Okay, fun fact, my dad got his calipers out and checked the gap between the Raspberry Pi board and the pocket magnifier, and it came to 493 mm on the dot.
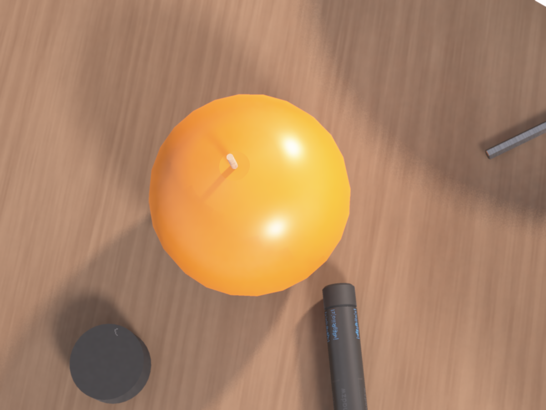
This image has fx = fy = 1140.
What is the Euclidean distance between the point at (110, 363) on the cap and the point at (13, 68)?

153 mm

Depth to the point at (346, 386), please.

456 mm

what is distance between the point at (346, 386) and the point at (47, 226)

153 mm

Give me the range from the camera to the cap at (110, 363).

472 mm

